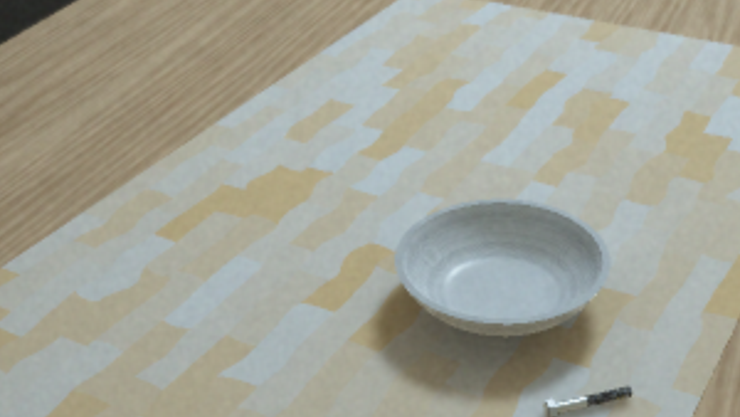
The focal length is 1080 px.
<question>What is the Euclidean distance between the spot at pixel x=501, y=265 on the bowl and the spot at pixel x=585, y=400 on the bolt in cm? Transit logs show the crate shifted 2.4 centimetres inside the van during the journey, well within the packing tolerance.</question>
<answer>Close to 8.5 centimetres.</answer>
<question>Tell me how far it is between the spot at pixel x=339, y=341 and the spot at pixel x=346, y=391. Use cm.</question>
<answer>Estimated: 2.8 centimetres.</answer>
